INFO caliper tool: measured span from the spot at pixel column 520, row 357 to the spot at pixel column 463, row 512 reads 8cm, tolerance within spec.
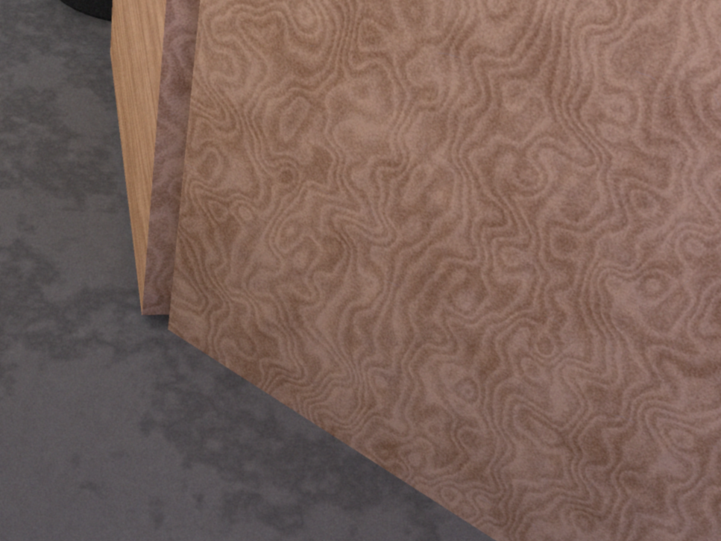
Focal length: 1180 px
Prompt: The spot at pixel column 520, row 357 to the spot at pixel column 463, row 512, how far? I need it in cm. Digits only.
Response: 8

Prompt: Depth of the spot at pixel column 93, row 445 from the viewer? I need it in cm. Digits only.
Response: 43

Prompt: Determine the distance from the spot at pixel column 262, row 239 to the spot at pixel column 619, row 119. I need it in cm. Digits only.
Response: 15

